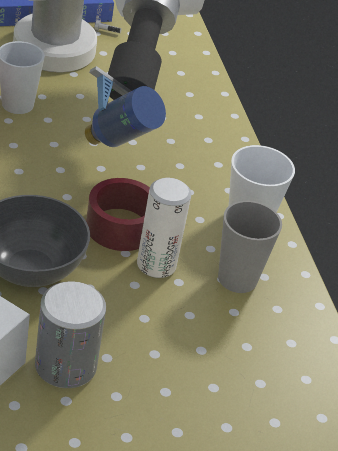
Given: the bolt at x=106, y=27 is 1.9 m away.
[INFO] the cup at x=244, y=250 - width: 0.07 m.
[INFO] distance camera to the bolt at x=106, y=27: 1.9 m.
